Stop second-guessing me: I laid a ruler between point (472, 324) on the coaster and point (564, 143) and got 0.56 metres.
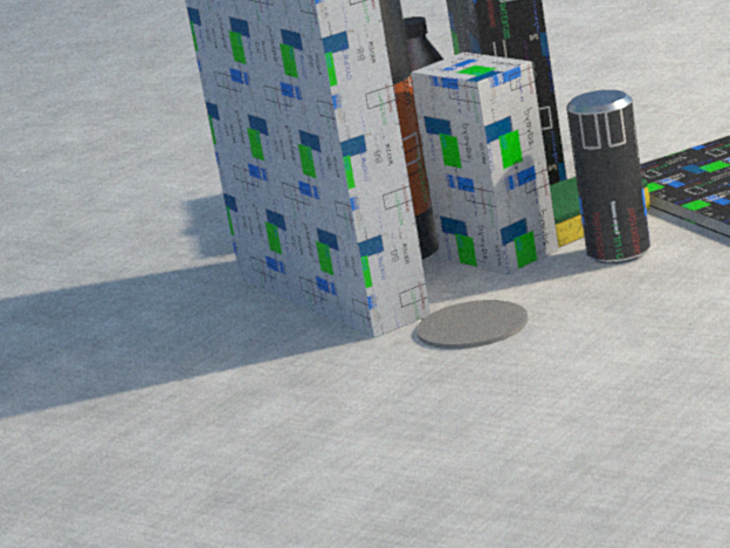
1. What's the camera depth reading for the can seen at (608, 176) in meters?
2.11 metres.
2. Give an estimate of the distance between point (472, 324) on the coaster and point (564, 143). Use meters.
0.56 metres.
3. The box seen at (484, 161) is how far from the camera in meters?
2.13 metres.
